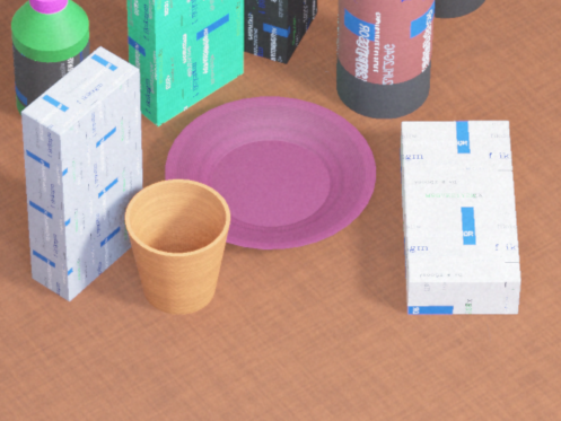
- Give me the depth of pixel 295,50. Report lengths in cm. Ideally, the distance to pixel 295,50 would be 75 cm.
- About 298 cm.
